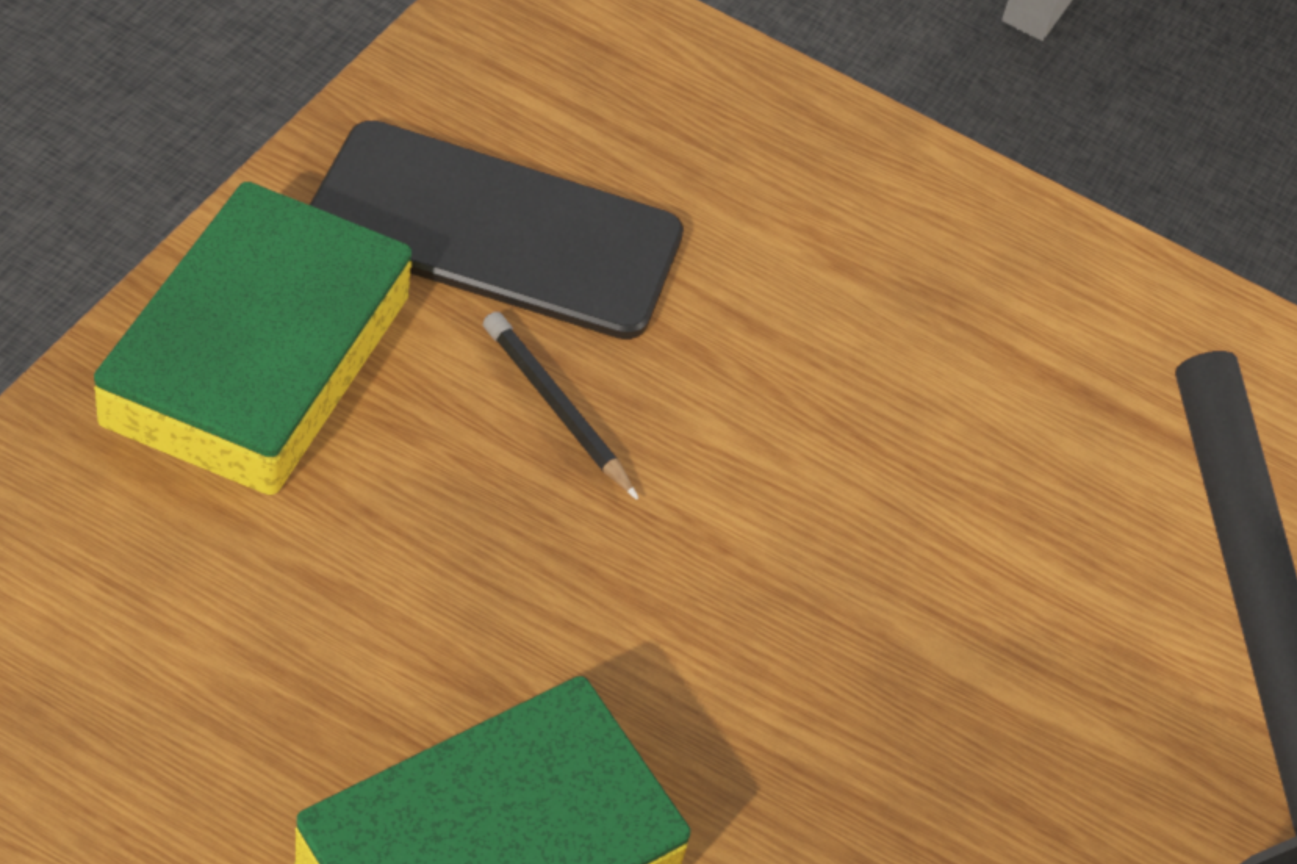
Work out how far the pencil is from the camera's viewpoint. 89.4 cm.
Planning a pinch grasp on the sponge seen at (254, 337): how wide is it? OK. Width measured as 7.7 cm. 7.7 cm.
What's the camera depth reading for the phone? 94.6 cm.
